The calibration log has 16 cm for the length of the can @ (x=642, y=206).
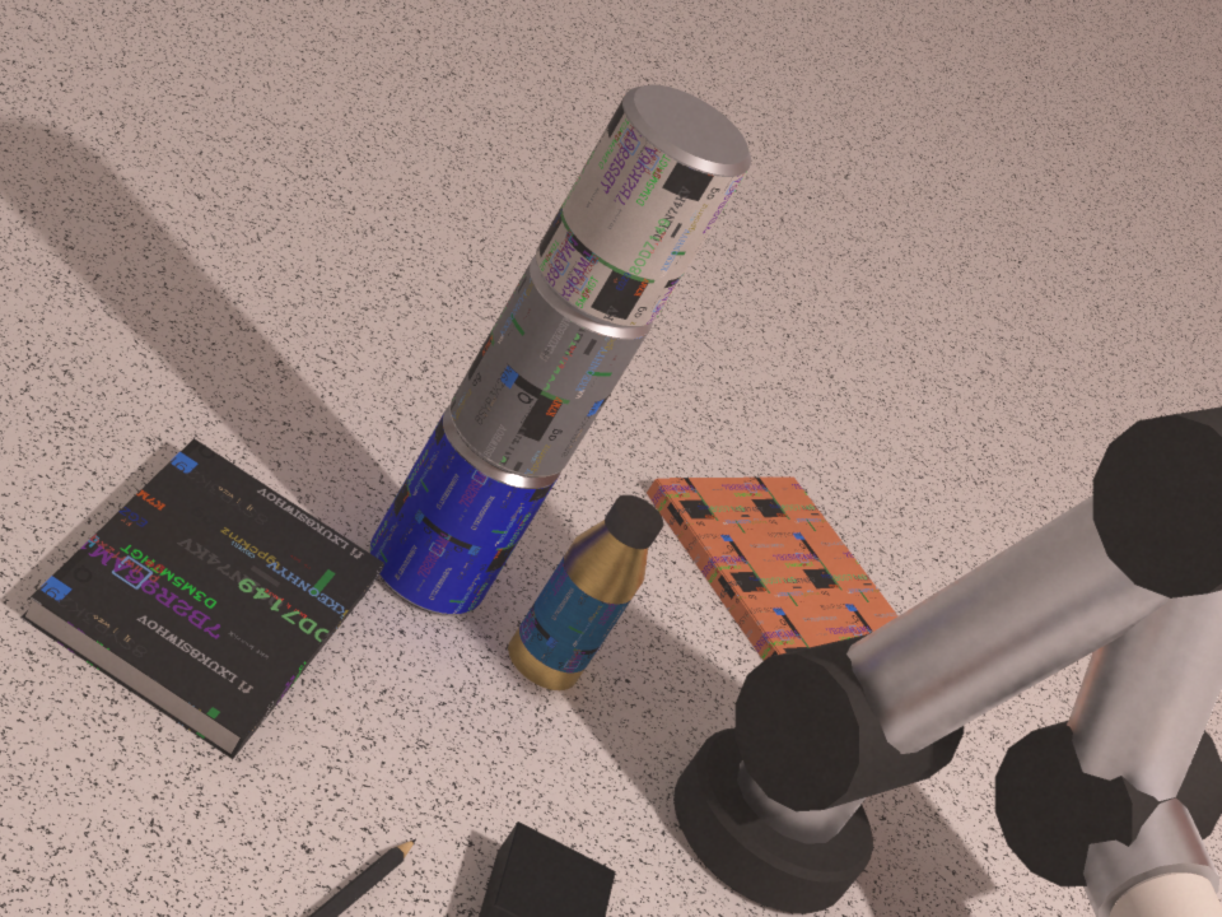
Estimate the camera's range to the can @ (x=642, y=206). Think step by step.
Real size ≈ 16.0 cm (as stated)
Edge pixels: (582, 313), (703, 102)
Size in the image = √((703 − 582)² + (313 − 102)²) = 243 px
Focal length ≈ 2530 px
Depth = focal length × real size / size in the image = 2530 × 16.0 / 243 = 166.6 cm
